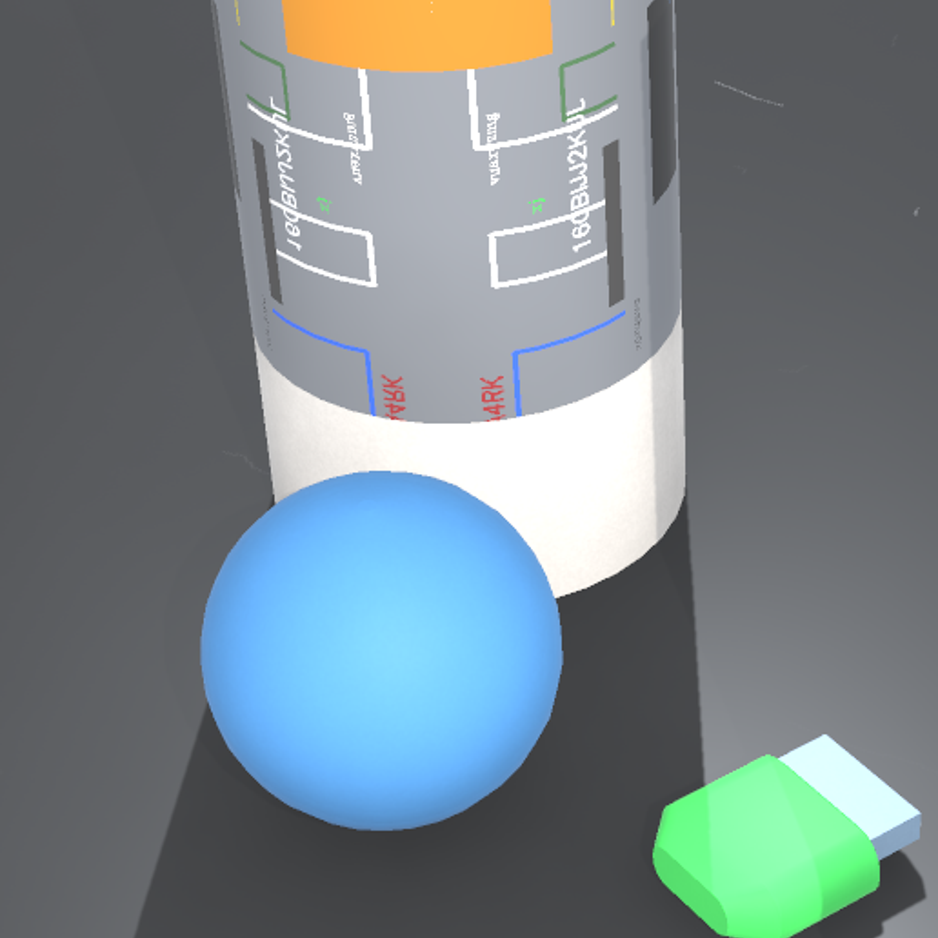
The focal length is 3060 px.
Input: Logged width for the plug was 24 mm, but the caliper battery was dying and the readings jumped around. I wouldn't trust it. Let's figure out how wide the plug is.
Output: Approx. 38 mm.
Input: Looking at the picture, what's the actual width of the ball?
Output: Approx. 55 mm.
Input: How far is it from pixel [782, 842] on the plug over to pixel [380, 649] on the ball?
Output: Approx. 69 mm.
